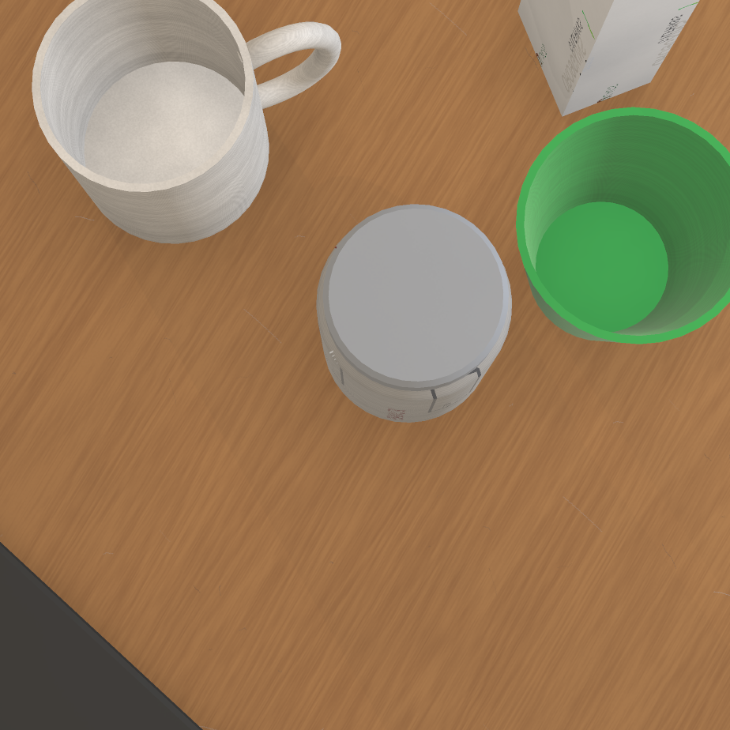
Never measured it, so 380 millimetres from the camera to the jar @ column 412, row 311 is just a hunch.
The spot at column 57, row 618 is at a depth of 642 millimetres.
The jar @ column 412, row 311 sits 550 millimetres from the camera.
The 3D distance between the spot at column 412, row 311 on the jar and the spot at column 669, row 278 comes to 157 millimetres.
